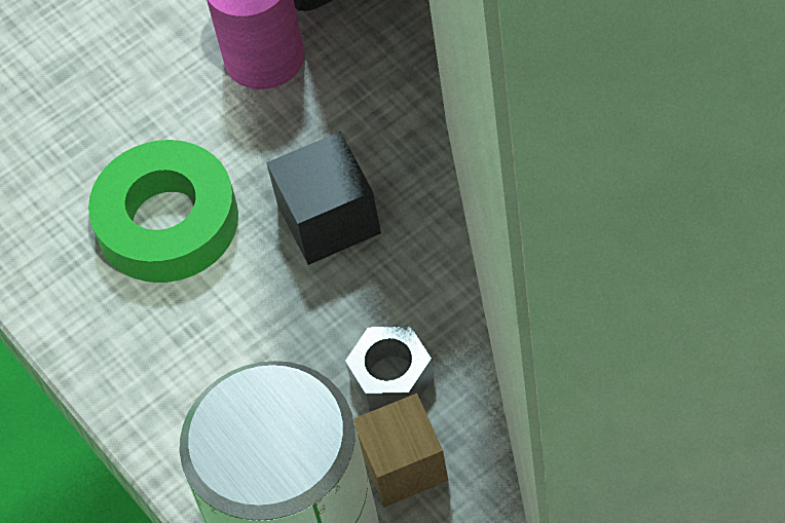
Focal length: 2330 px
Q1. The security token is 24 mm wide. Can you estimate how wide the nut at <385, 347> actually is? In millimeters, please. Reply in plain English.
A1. 34 mm, roughly.

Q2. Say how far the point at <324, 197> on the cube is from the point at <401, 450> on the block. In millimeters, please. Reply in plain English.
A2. My estimate is 127 mm.

